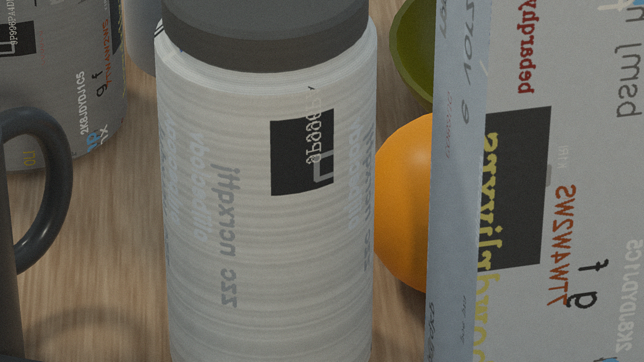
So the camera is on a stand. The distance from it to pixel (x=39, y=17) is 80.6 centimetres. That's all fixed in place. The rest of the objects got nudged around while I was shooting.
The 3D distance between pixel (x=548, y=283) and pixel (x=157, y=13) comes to 28 centimetres.
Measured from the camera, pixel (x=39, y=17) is 80.6 centimetres away.
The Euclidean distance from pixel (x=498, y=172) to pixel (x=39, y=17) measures 23.8 centimetres.
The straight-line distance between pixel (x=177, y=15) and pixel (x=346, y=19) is 5.2 centimetres.
